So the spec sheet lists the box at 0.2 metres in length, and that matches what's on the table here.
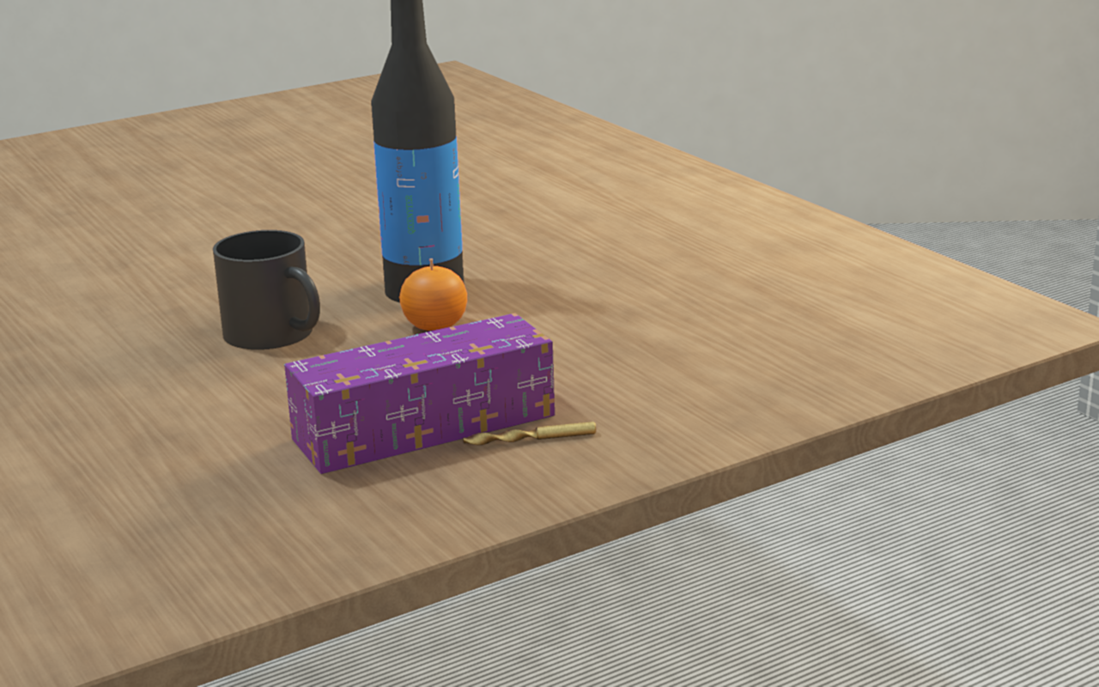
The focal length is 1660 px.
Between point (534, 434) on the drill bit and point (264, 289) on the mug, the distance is 0.3 metres.
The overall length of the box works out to 0.2 metres.
